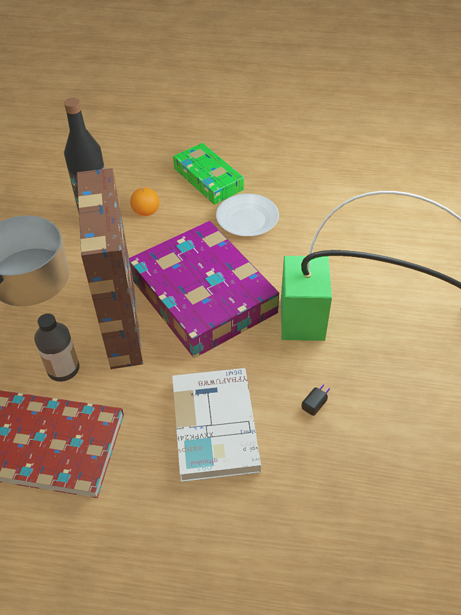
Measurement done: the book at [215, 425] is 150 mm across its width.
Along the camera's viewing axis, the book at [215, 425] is 1295 mm out.
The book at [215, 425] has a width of 150 mm.
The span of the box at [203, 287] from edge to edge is 235 mm.
